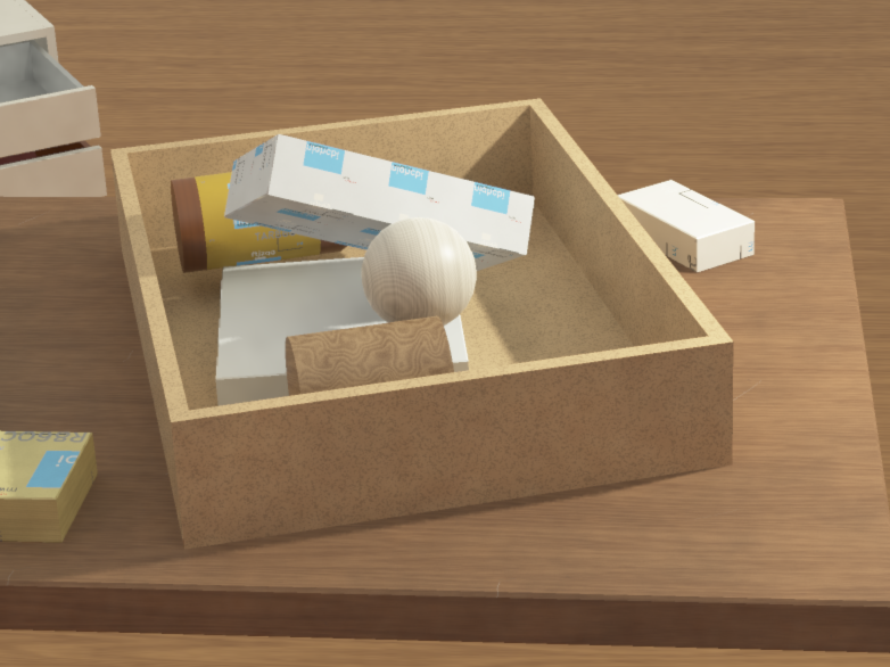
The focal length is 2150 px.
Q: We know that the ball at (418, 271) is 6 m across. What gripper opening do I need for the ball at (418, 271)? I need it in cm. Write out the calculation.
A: 6 m can't be right, so I'll go by the picture.
Distance from the camera ≈ 122.9 cm
Edges: (362, 267), (474, 273)
Apparent span = √((474 − 362)² + (273 − 267)²) = 112 px
Actual span = distance from the camera × apparent span / focal length = 122.9 × 112 / 2150 = 6.4 cm
